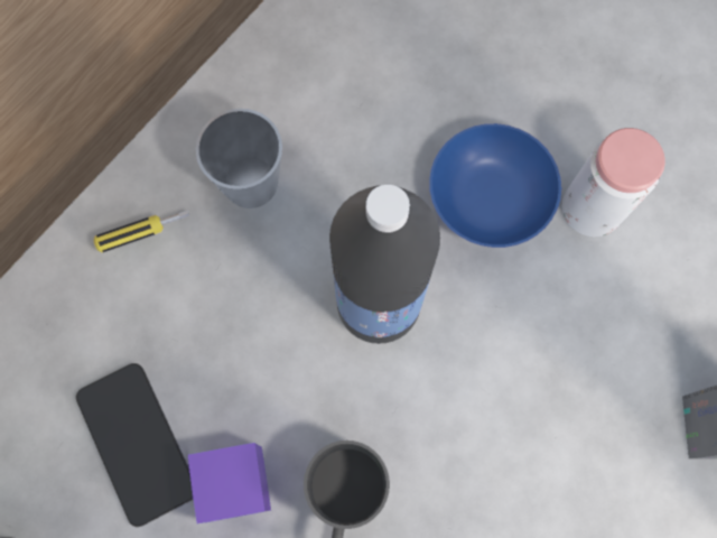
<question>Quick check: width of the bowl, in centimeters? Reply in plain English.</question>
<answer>The width across the bowl works out to 13.6 centimeters.</answer>
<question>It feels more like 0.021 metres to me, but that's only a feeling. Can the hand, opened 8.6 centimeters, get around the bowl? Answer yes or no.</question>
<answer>no</answer>
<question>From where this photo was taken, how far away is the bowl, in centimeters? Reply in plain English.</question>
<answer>The bowl sits 94.1 centimeters from the camera.</answer>
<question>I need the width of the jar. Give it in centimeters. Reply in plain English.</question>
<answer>For the jar, the width is 6.3 centimeters.</answer>
